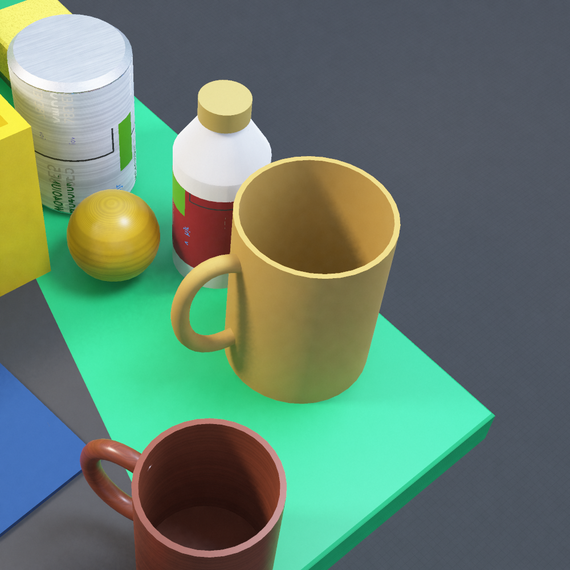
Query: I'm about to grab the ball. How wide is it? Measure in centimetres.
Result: 5.5
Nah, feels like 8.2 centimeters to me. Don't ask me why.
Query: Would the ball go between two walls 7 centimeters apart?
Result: Yes.
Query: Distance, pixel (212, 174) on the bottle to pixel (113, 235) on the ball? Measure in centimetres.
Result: 7.4
